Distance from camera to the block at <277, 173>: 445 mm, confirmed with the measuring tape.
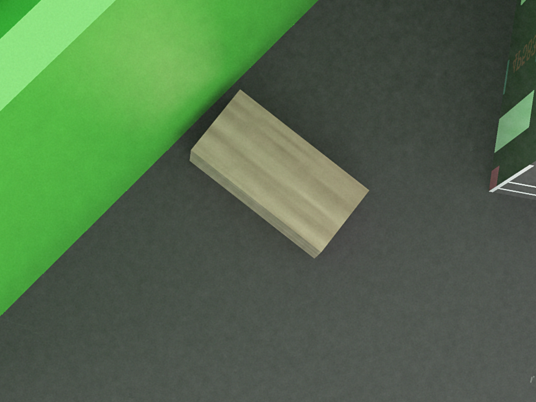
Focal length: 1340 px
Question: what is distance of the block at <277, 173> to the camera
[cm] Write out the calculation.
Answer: Depth = 44.5 cm (given)
So the depth is 44.5 cm.
